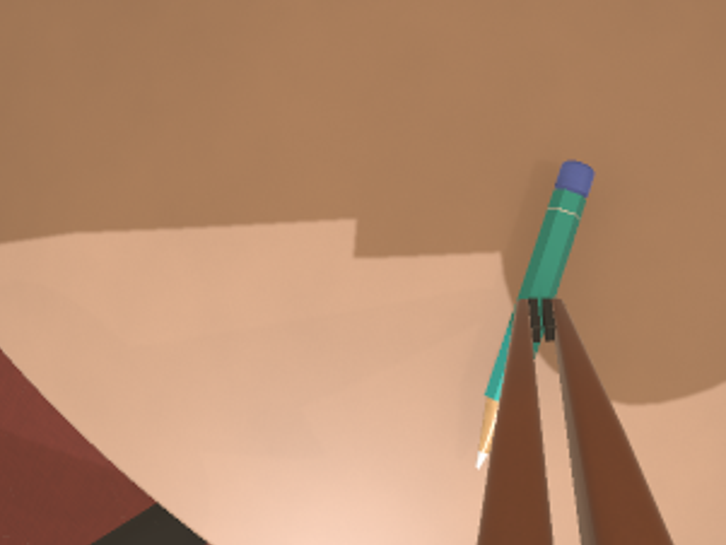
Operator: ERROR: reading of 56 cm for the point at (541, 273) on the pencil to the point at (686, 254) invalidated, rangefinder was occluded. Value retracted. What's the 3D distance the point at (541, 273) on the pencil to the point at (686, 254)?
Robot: 4.4 cm
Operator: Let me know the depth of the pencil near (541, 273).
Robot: 15.7 cm
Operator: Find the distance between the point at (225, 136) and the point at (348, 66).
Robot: 4.1 cm
